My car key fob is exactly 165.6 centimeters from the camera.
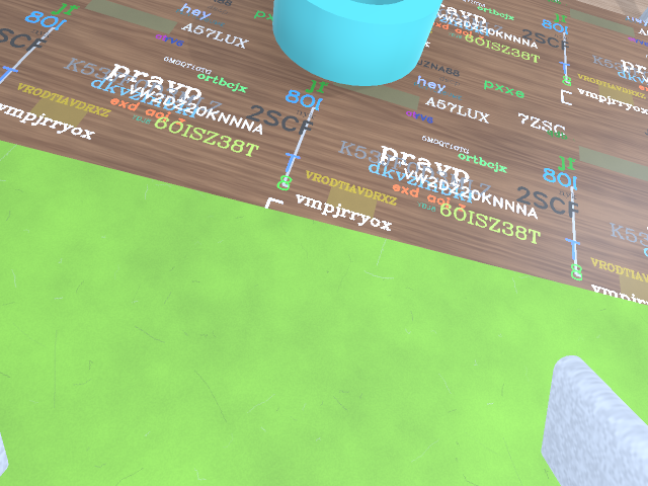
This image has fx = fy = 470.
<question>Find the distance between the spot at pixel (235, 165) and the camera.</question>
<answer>27.3 centimeters</answer>
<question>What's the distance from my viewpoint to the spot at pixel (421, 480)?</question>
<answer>20.2 centimeters</answer>
